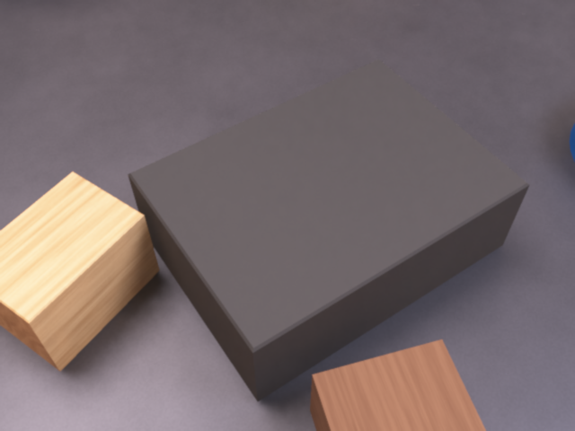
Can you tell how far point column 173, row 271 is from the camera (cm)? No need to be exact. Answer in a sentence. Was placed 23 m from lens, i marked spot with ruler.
It looks closer to 23 centimetres, so I'd double-check that 23 m.
